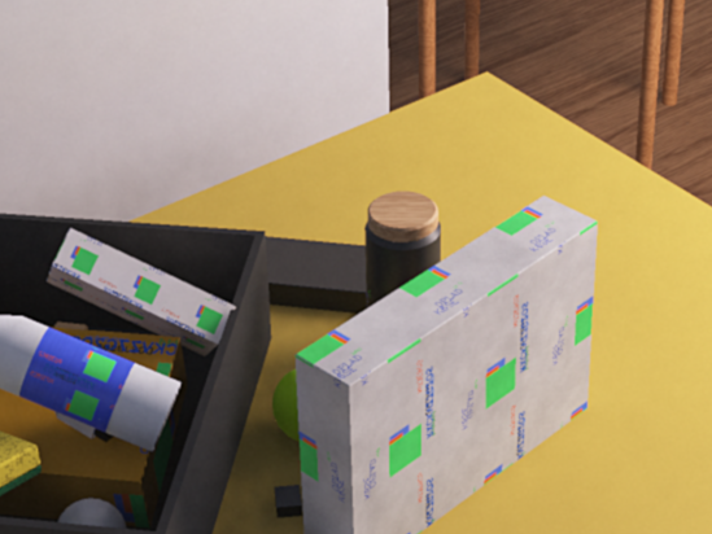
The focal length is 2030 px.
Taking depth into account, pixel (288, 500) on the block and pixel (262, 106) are 77 cm apart.
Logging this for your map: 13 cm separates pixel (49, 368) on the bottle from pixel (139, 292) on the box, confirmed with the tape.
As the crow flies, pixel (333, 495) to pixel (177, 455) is 21 cm.
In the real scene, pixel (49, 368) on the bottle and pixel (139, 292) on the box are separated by 13 cm, point to point.
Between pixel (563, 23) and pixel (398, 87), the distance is 41 cm.
